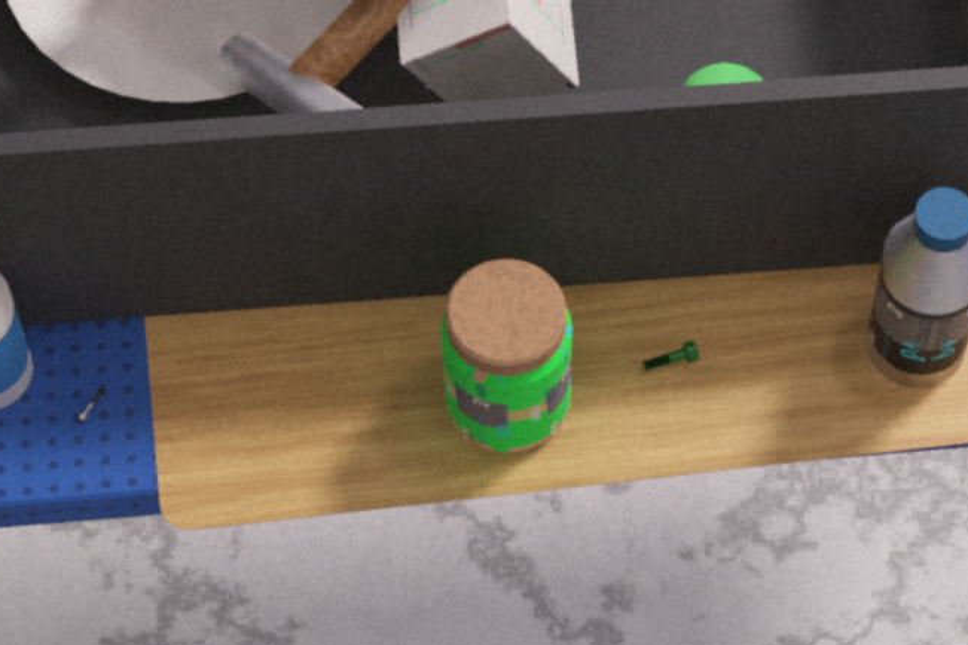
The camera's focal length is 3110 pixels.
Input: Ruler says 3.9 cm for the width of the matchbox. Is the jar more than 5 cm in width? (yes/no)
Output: yes
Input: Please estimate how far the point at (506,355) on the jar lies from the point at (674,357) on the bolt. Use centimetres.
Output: 14
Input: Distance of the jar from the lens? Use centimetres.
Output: 155
